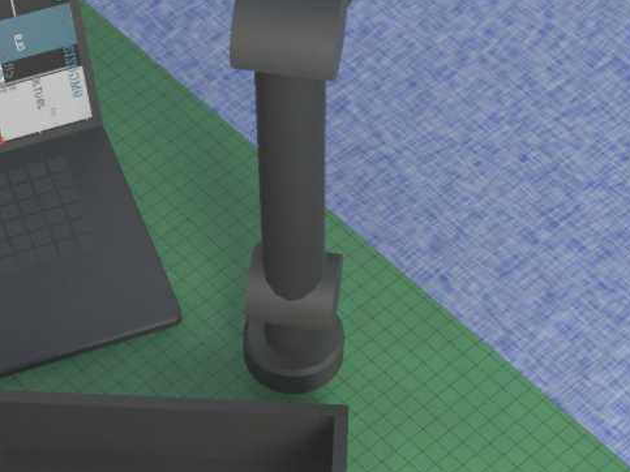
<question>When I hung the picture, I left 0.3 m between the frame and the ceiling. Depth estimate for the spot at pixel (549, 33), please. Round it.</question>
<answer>It's roughly 3 m from the lens.</answer>
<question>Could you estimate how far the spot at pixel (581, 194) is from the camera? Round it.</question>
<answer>2.8 m from the camera.</answer>
